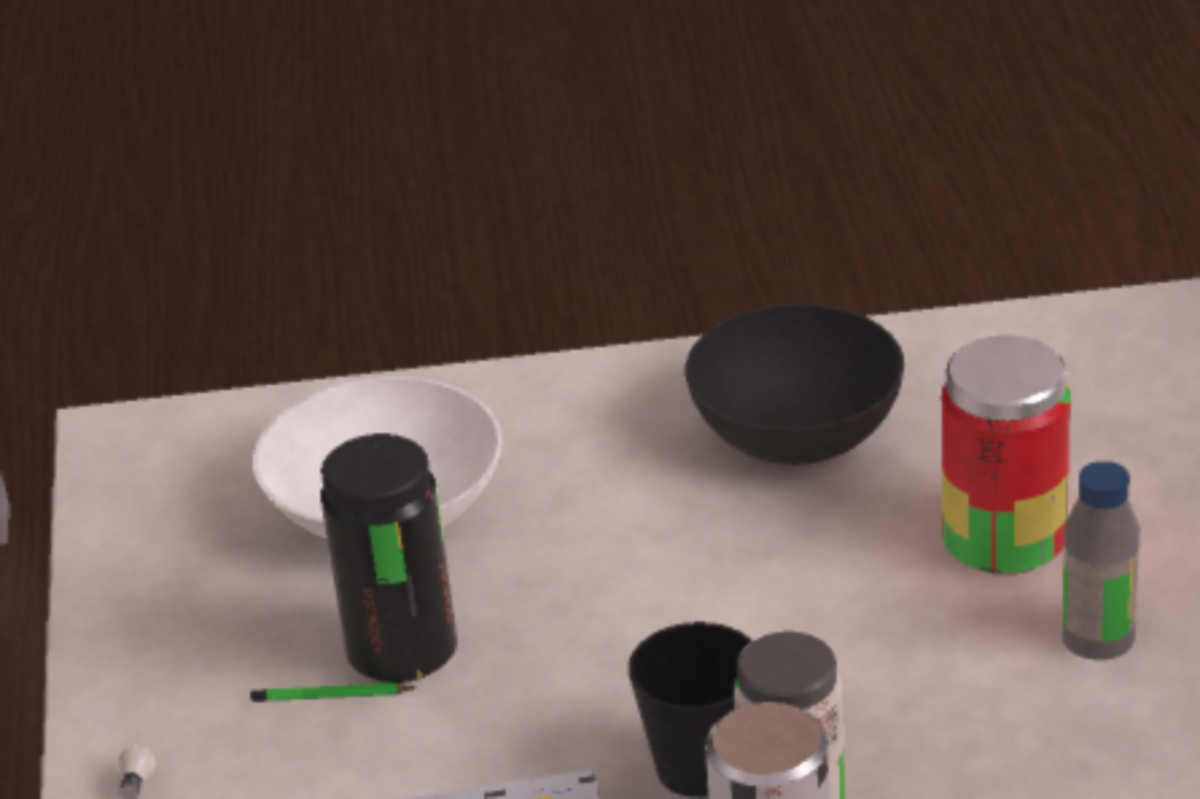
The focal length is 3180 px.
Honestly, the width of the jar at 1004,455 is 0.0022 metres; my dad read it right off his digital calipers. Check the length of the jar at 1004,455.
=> It comes to about 0.15 metres.
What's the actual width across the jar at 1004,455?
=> It looks closer to 0.08 metres, so I'd double-check that 0.0022 metres.
